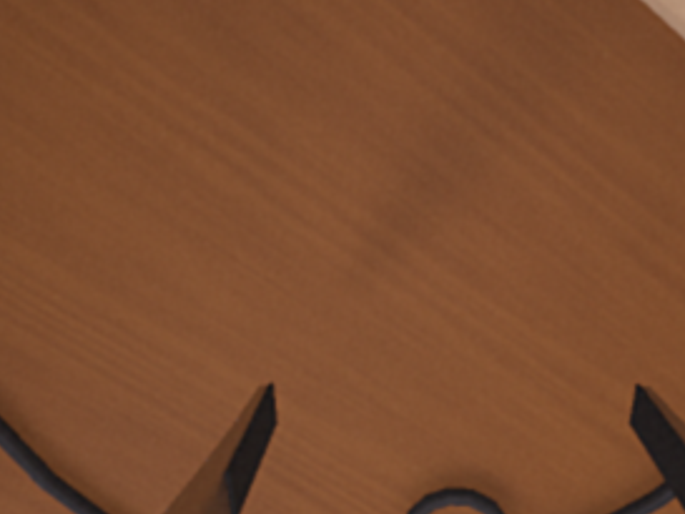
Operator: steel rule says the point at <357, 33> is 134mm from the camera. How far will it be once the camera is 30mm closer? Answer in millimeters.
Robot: 104mm
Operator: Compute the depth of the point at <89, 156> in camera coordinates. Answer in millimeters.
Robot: 152mm
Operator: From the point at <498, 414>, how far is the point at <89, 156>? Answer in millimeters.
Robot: 124mm
